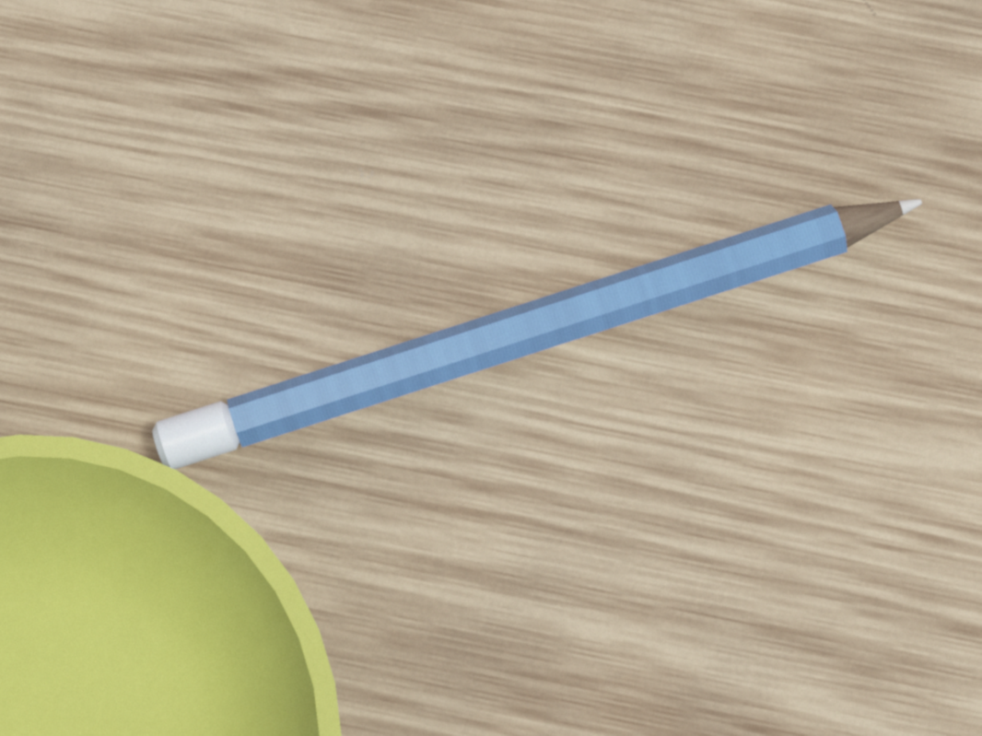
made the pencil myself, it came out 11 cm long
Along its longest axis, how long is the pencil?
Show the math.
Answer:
Actual size ≈ 11.0 cm (given)
No estimate is needed, so the answer is 11.0 cm.
